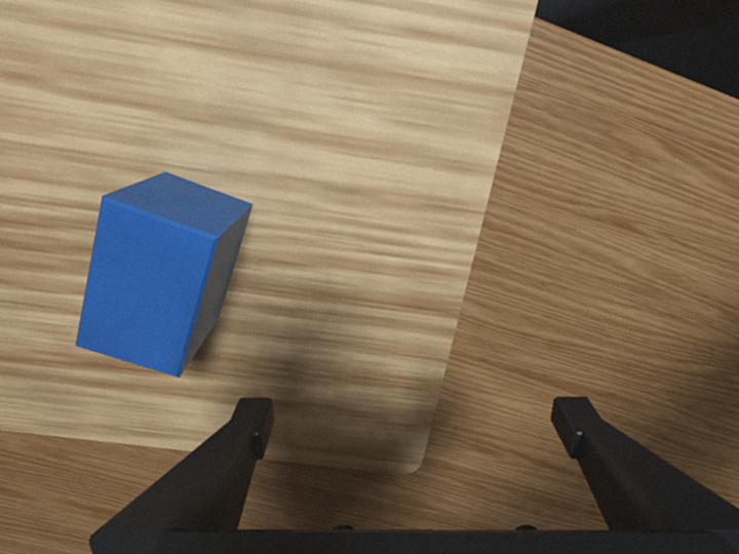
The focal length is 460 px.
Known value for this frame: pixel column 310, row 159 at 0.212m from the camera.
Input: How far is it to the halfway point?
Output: 0.106m
